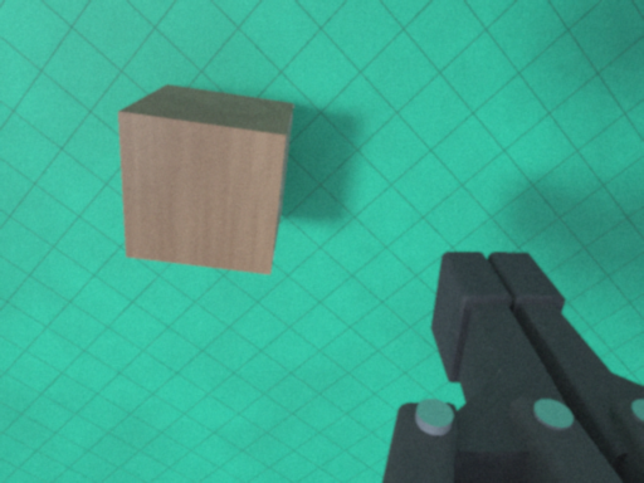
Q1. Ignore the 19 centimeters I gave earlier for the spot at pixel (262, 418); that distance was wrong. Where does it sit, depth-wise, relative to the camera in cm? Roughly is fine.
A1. 21

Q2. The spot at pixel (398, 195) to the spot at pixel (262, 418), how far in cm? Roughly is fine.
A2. 12

